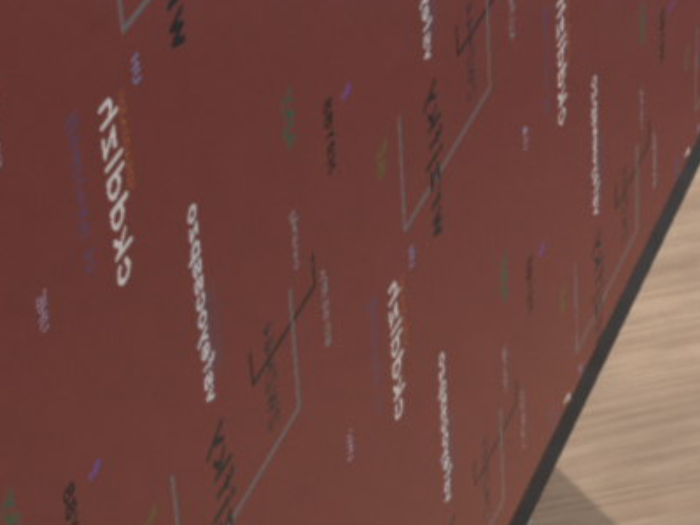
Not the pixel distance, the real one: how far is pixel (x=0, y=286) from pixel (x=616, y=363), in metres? 0.57m or so.
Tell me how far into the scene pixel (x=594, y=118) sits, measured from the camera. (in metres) 0.649m or so.
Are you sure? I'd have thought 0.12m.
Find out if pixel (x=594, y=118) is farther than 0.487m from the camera yes
